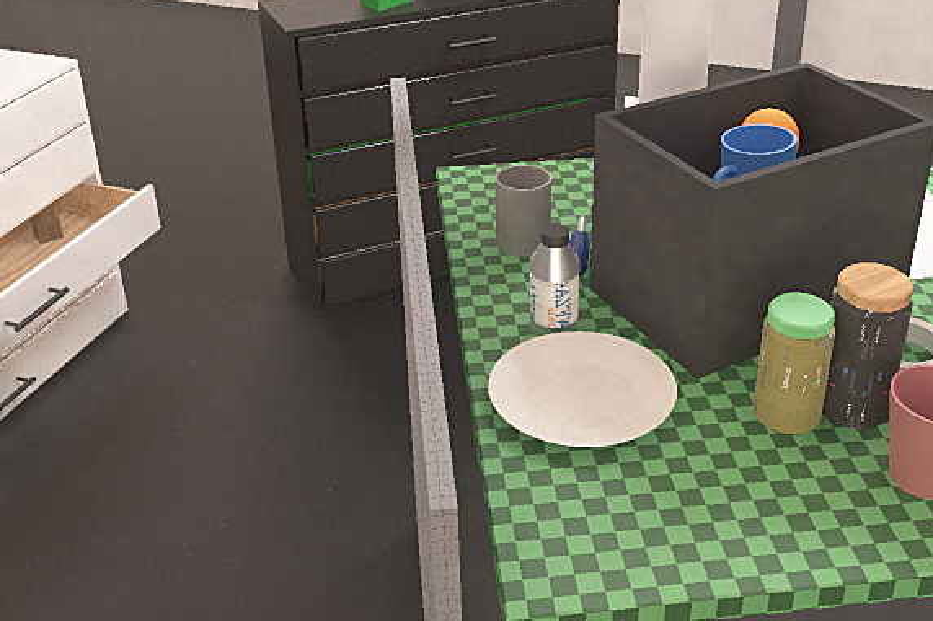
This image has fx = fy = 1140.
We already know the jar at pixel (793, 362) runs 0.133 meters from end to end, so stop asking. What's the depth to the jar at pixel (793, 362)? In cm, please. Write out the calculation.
Physical size ~ 13.3 cm (given)
Edge pixels: (784, 432), (804, 294)
Size in the image = sqrt((804 - 784)**2 + (432 - 294)**2) = 139 px
Distance = focal length * physical size / size in the image = 1140 * 13.3 / 139 = 109.1 cm
